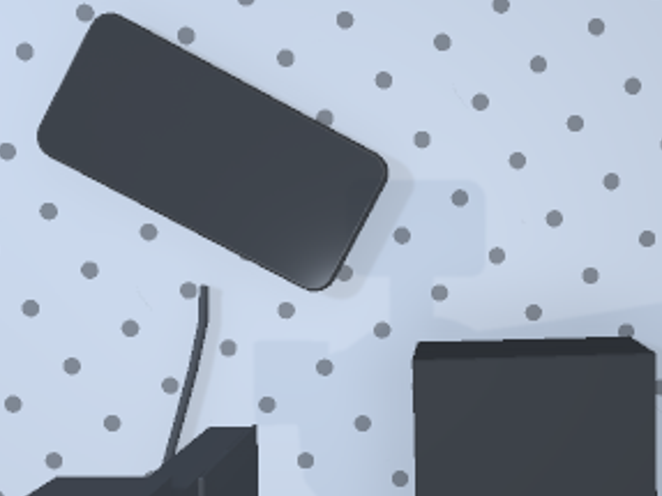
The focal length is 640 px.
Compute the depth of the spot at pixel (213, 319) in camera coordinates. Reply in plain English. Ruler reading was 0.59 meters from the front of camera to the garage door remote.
Approximately 0.314 meters.
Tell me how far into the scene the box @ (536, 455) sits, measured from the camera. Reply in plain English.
Estimated at 0.249 meters.
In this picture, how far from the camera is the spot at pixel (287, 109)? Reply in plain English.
It's 0.295 meters away.
